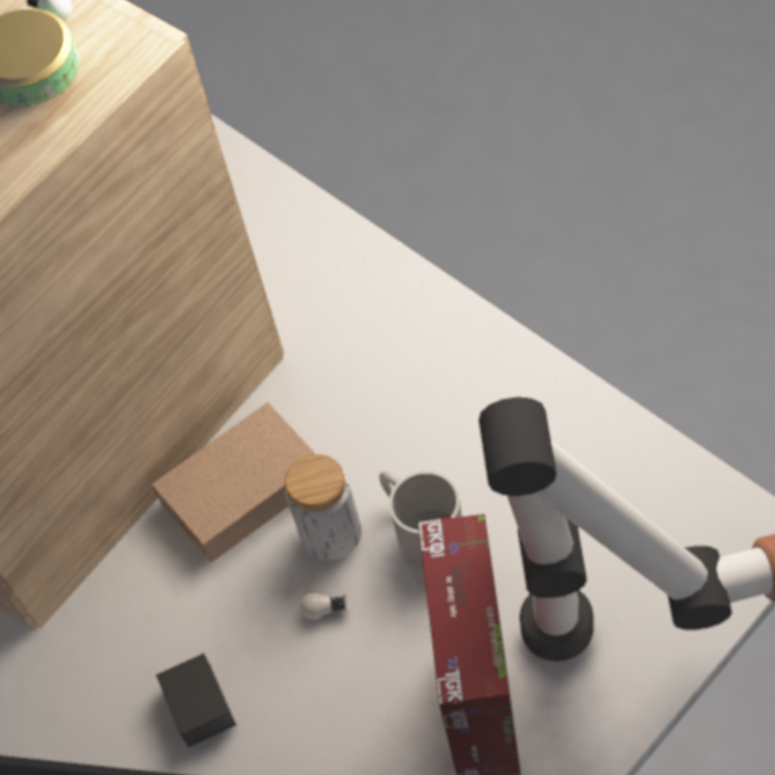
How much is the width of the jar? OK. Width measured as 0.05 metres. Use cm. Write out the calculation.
Real size ≈ 5.0 cm (as stated)
No estimate is needed, so the answer is 5.0 cm.
